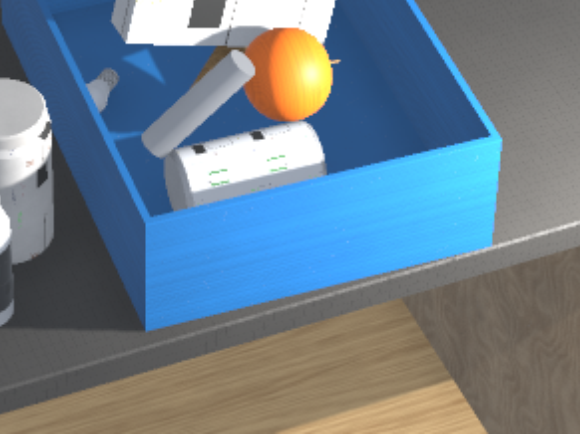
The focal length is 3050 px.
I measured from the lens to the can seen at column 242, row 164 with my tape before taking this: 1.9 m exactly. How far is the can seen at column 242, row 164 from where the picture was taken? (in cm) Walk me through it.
Depth ≈ 190.0 cm (as stated)
So the depth is 190.0 cm.
